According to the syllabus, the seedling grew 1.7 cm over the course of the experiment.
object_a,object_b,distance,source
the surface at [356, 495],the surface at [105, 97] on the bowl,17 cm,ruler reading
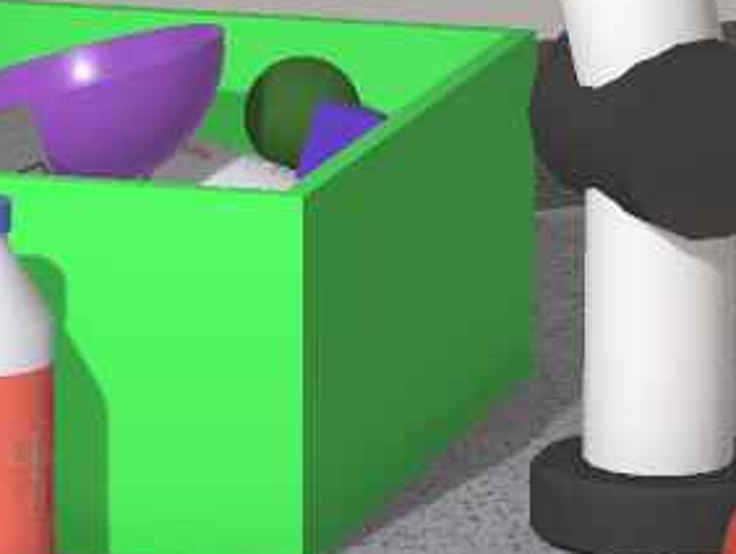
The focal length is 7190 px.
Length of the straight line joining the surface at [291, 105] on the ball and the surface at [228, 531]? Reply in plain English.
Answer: The direct distance between the surface at [291, 105] on the ball and the surface at [228, 531] works out to 24 cm.
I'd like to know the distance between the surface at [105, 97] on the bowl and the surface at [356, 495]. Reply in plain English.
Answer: Taking depth into account, the surface at [105, 97] on the bowl and the surface at [356, 495] are 17 cm apart.
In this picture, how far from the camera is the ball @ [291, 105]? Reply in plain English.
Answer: In camera coordinates, the ball @ [291, 105] has a depth of 255 cm.
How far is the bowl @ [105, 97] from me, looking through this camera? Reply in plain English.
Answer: The range from the camera to the bowl @ [105, 97] is 247 cm.
